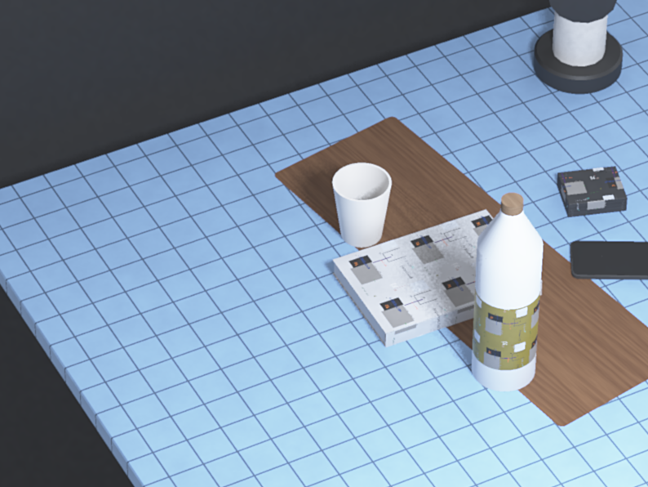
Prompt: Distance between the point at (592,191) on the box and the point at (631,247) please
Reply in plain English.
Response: Looks like 0.4 ft.

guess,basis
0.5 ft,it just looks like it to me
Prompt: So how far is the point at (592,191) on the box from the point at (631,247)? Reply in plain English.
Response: Close to 0.4 ft.

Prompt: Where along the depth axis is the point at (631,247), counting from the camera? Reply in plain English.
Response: 15.3 ft or so.

